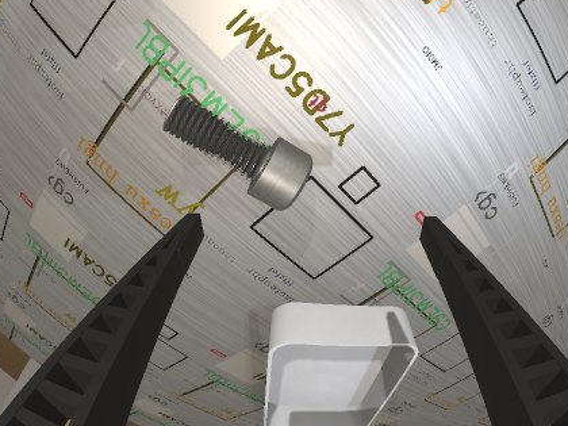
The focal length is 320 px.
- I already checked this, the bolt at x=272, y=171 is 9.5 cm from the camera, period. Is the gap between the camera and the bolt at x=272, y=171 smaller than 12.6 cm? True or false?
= True.
